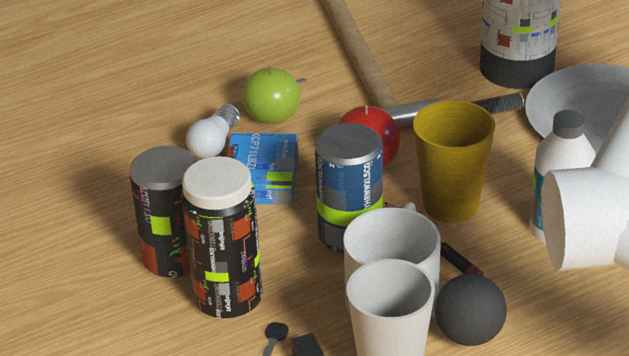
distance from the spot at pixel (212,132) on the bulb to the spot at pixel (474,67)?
About 0.35 m.
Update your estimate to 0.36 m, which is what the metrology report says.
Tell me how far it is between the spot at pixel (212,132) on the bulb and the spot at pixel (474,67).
0.36 m.
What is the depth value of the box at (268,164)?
About 1.51 m.
